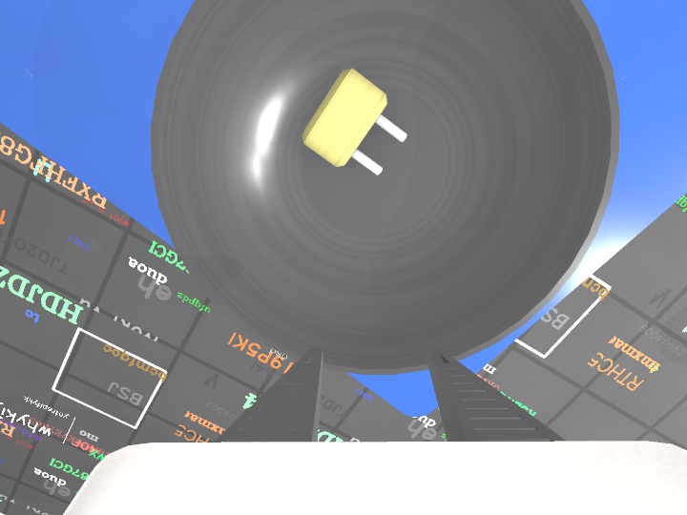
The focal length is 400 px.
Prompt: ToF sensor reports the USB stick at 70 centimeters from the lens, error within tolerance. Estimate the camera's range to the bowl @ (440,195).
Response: 20.6 centimeters

